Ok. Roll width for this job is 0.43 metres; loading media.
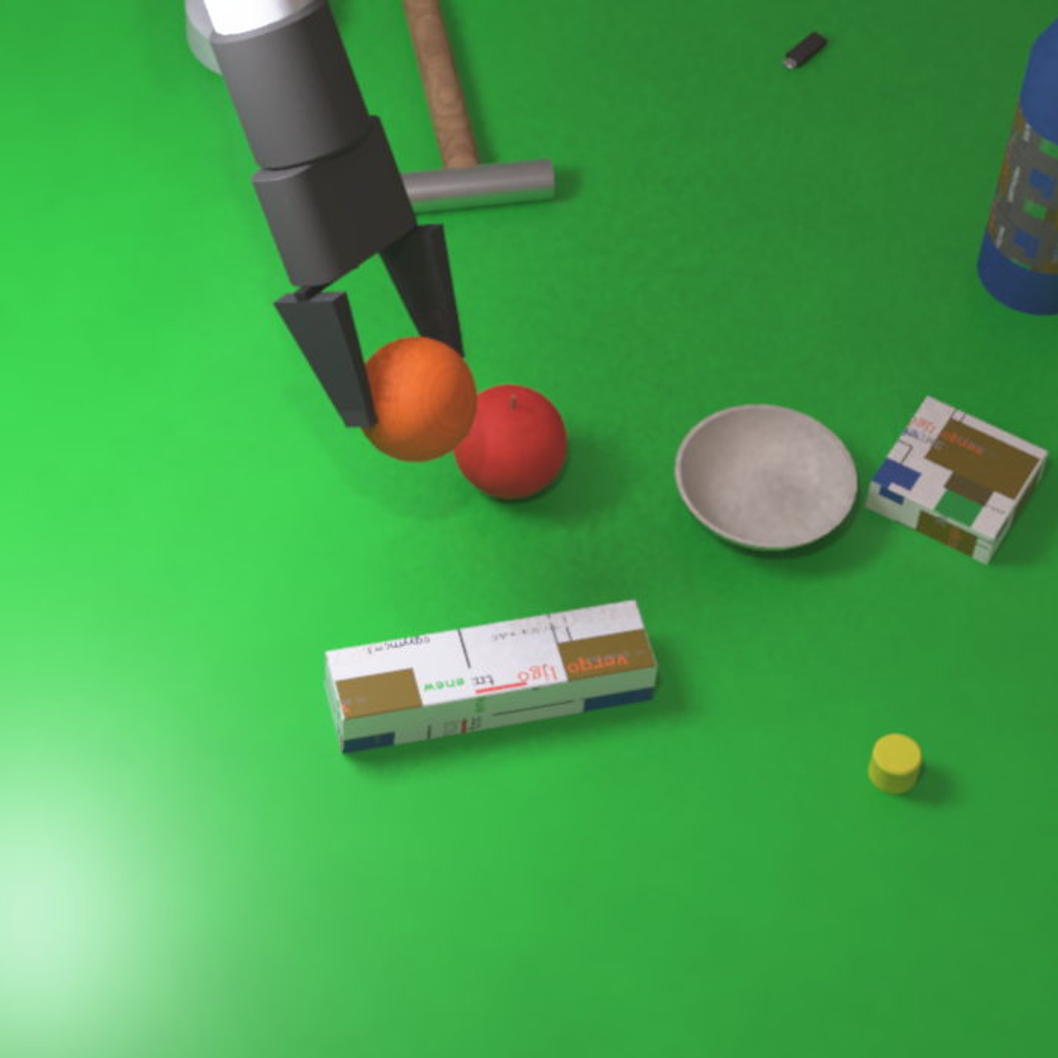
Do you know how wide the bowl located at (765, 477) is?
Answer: 0.11 metres
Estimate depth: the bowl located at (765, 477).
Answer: 1.95 metres
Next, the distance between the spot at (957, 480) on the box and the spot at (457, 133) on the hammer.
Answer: 0.41 metres
